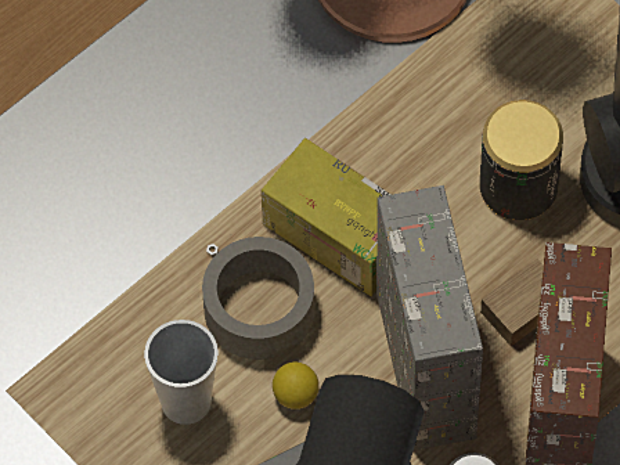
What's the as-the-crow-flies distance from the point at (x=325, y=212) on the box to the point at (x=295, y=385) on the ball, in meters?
0.16 metres.
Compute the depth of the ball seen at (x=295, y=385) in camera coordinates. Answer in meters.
3.5 metres.
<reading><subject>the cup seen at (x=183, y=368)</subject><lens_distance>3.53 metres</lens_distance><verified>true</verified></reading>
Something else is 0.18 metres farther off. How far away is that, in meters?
3.71 metres.
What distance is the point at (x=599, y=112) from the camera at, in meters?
3.51 metres.
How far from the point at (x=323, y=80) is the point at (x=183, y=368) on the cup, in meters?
0.34 metres.
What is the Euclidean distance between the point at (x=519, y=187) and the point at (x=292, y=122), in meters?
0.25 metres.
